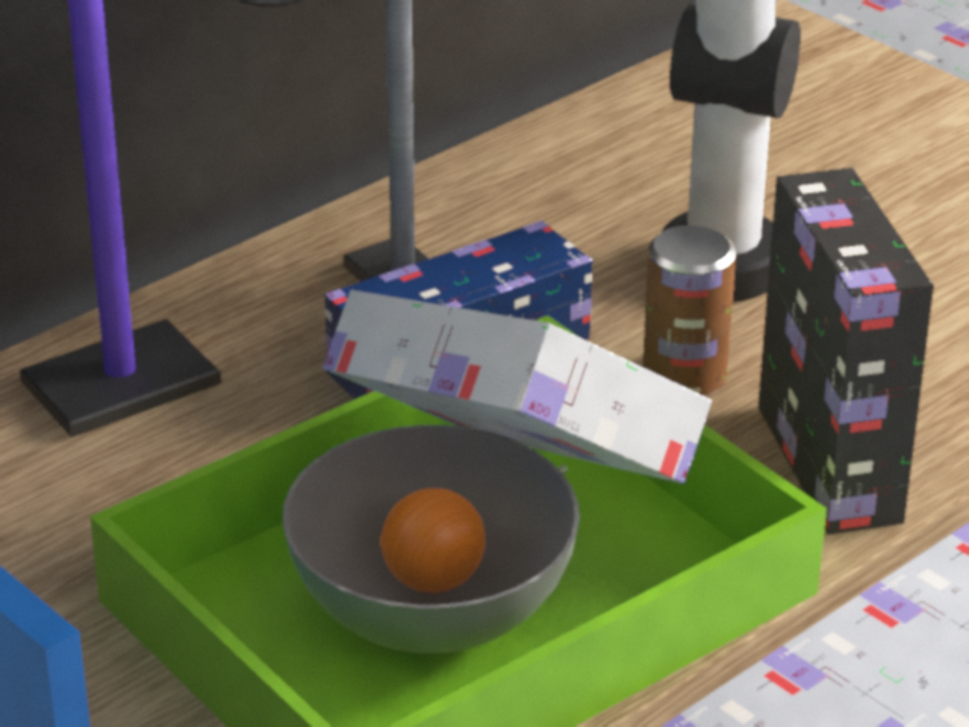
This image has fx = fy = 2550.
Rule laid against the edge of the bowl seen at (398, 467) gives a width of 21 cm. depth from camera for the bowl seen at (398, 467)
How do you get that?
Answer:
Real size = 21.0 cm (given)
Edges: (286, 539), (574, 539)
Size in the image = 574 - 286 = 288 px
Distance from the camera = focal length · real size / size in the image = 2550 · 21.0 / 288 = 185.9 cm
